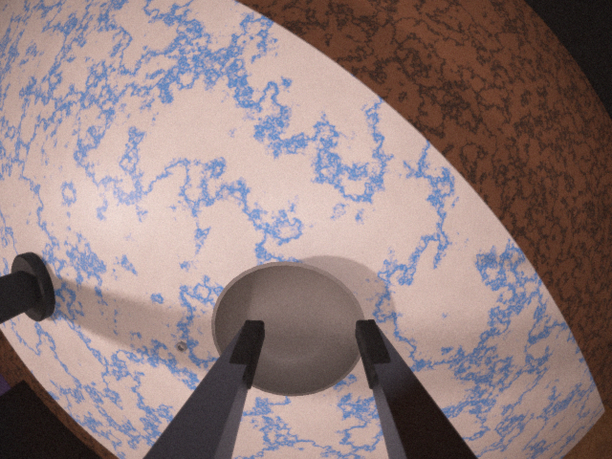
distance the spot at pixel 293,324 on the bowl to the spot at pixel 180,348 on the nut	117 mm.
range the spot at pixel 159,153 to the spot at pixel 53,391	439 mm.
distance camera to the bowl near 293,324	226 mm.
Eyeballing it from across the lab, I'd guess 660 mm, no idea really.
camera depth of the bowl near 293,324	226 mm.
